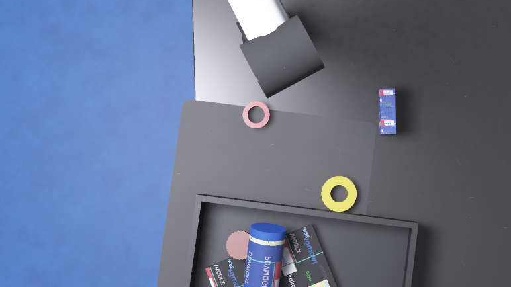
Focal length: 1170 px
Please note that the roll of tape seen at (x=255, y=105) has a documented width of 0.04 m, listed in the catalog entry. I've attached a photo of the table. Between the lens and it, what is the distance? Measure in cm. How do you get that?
Actual span: about 4.0 cm (given)
Edges: (243, 115), (269, 115)
Span in pixels = 269 - 243 = 26 px
Distance from the camera = focal length * actual span / span in pixels = 1170 * 4.0 / 26 = 180.0 cm
